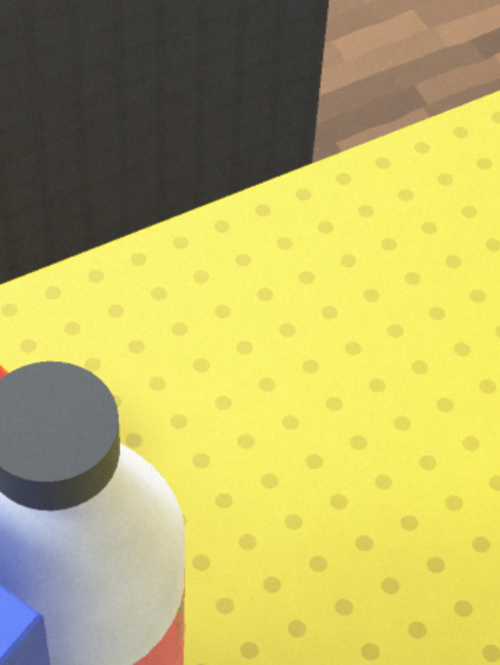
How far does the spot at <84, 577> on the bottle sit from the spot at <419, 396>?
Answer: approx. 227 mm
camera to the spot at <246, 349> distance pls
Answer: approx. 608 mm
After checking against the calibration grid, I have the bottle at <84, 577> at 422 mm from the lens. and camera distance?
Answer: 422 mm
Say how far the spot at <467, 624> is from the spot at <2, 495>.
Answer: approx. 227 mm
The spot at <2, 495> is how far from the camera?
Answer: approx. 414 mm
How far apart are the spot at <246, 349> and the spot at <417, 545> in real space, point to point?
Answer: approx. 97 mm
